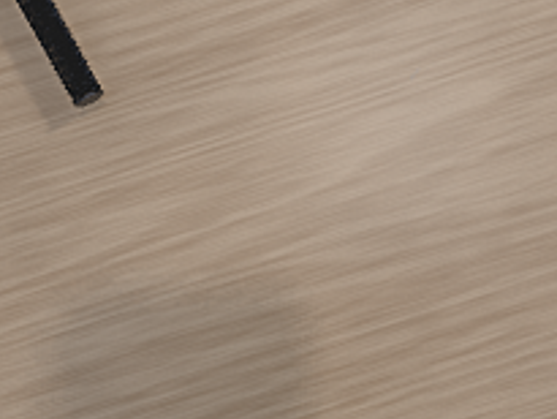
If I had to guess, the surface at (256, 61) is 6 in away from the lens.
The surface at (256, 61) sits 7 in from the camera.
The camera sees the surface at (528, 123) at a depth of 7 in.
